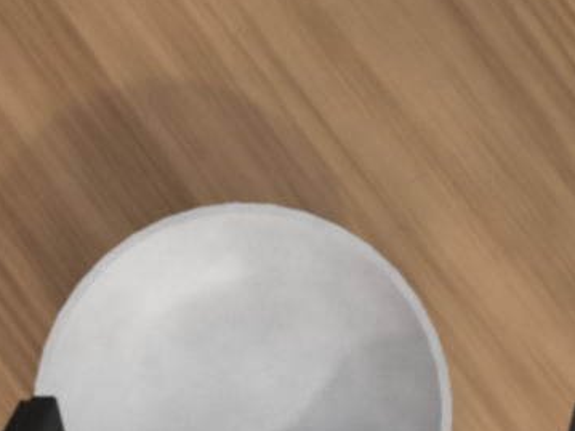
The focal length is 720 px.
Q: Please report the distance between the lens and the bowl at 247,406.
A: 24.7cm.
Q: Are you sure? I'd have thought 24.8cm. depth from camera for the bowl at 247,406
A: 24.7cm.
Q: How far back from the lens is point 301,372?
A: 24.7cm.
